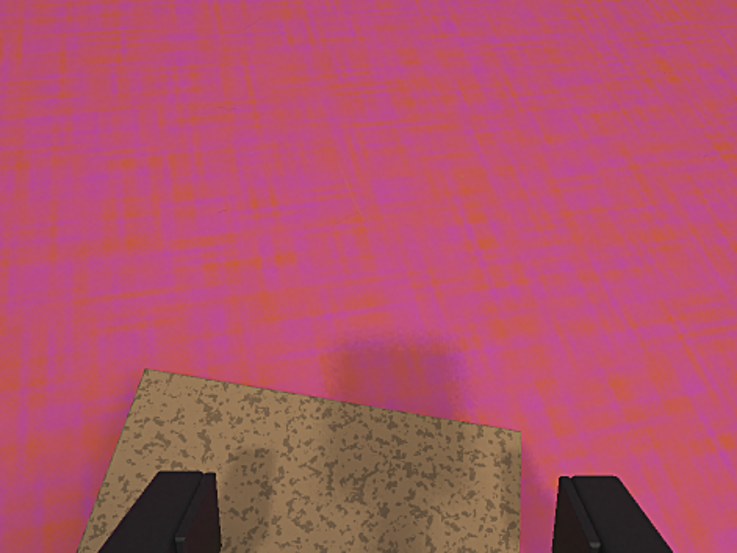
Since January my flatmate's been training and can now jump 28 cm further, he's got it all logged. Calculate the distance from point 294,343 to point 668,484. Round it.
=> About 14 cm
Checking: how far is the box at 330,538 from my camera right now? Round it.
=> About 19 cm
